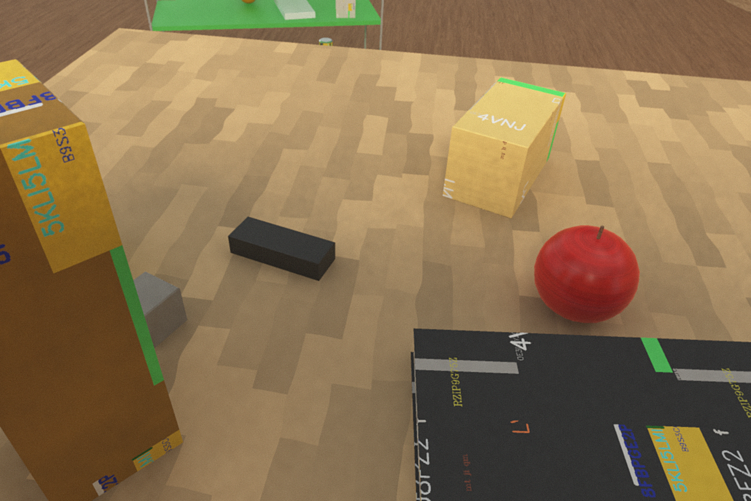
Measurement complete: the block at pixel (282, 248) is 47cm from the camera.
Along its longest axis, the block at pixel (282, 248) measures 8.8cm.
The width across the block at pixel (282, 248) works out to 3.4cm.
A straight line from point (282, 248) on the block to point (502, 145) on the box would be 21.1cm long.
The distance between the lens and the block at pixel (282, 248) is 47cm.
